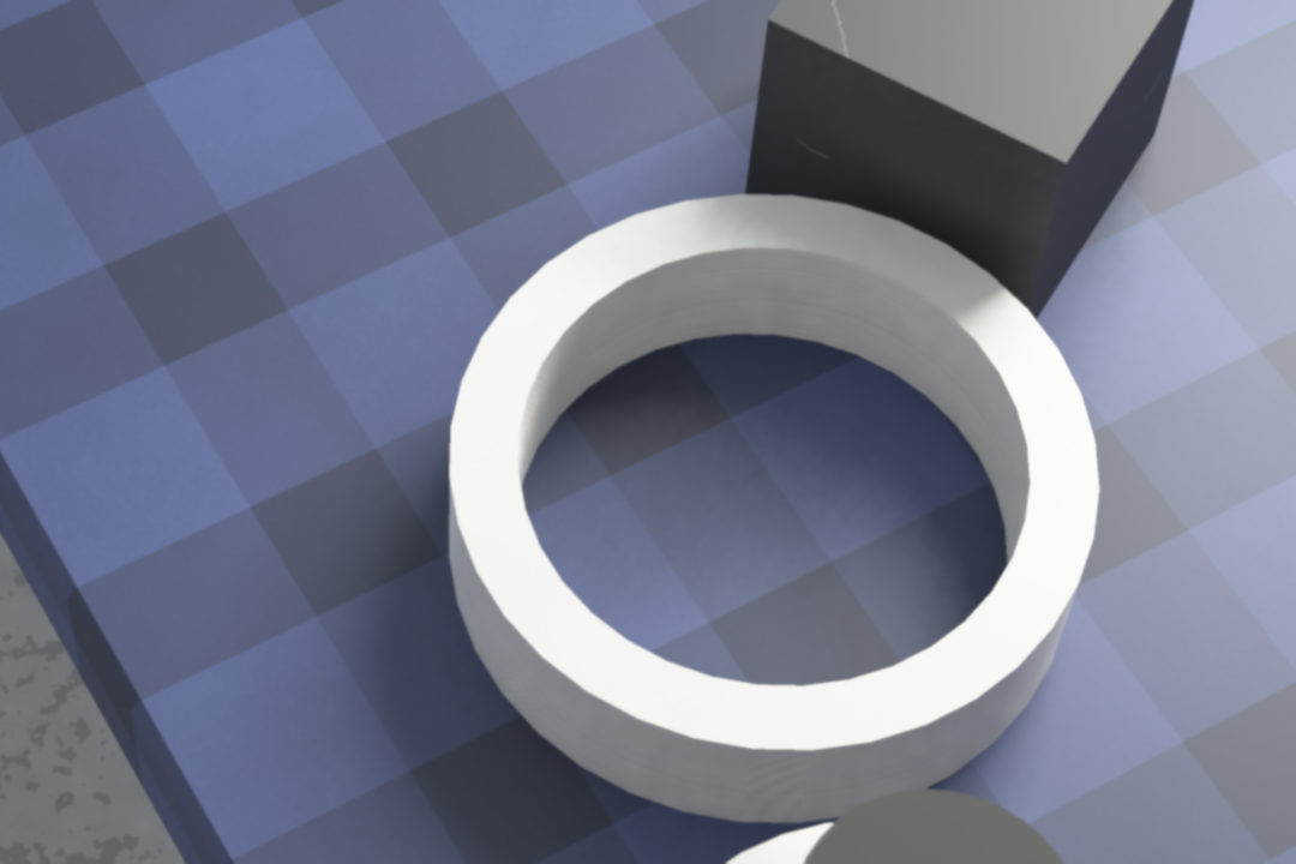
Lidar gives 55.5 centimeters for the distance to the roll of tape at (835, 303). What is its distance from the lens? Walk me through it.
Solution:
Depth = 55.5 cm, as given
Answer: 55.5 cm
